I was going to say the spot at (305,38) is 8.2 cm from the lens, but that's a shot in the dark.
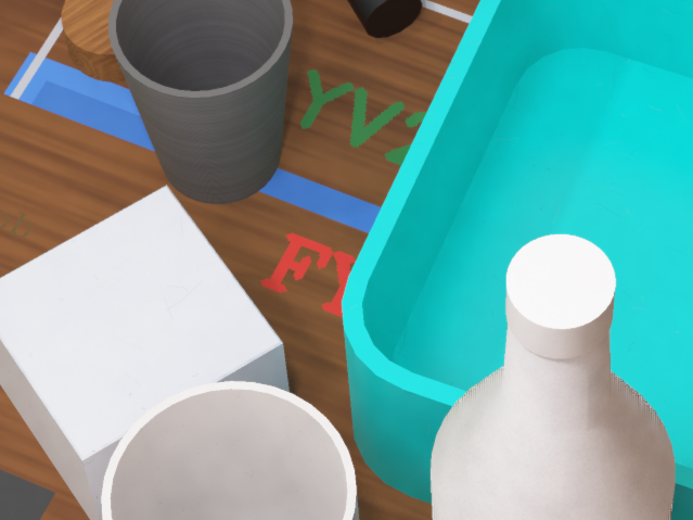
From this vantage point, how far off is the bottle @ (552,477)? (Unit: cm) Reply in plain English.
The bottle @ (552,477) has a depth from the camera of 81.1 cm.
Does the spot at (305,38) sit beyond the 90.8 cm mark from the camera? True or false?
true
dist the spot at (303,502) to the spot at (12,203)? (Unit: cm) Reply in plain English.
A straight line from the spot at (303,502) to the spot at (12,203) would be 19.8 cm long.
